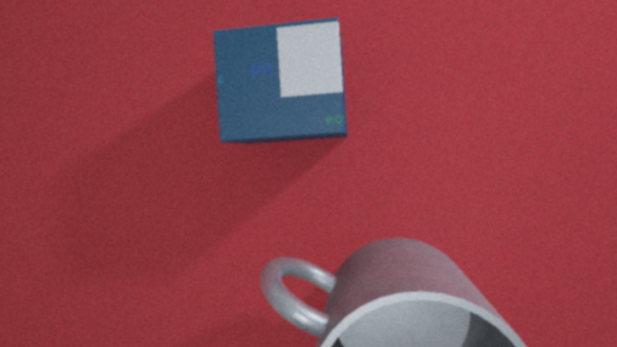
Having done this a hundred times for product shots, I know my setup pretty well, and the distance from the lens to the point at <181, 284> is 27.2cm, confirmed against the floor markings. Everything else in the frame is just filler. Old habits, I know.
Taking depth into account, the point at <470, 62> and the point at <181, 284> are 20cm apart.
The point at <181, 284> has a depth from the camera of 27.2cm.
